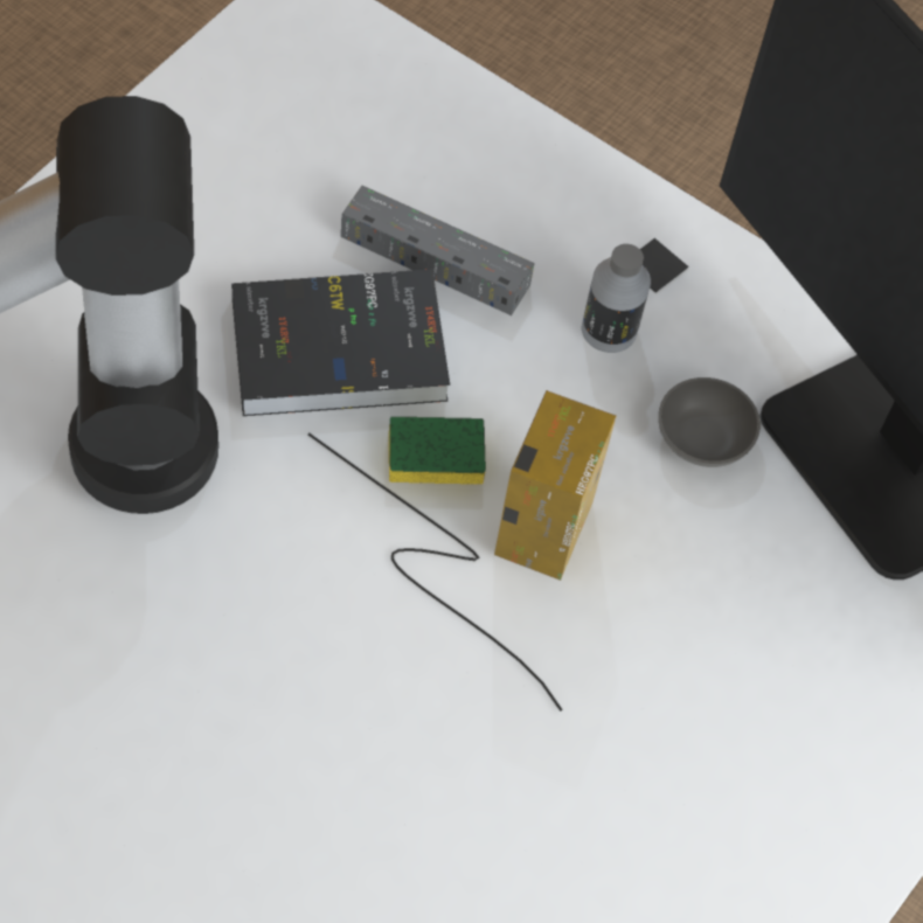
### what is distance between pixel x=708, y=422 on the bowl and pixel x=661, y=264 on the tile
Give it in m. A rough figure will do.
Around 0.2 m

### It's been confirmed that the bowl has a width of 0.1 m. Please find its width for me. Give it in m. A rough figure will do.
0.1 m

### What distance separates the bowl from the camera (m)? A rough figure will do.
Around 2.2 m

